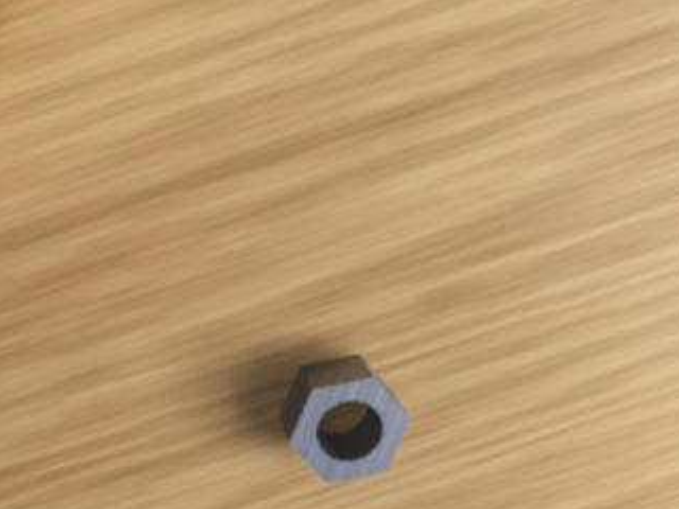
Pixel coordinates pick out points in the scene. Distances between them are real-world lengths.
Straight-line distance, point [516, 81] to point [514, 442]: 9.4 cm.
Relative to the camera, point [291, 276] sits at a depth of 28.2 cm.
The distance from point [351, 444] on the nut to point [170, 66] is 10.4 cm.
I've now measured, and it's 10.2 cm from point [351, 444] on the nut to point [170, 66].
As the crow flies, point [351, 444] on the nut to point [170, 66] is 10.2 cm.
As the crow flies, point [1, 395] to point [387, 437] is 9.2 cm.
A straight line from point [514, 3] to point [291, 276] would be 7.9 cm long.
